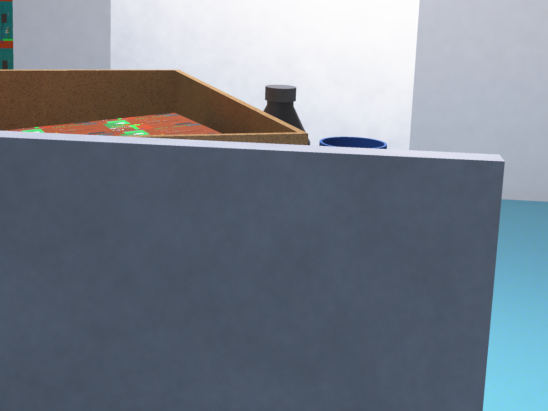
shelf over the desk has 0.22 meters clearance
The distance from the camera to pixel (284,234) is 0.62 meters.
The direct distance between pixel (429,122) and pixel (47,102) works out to 3.5 meters.
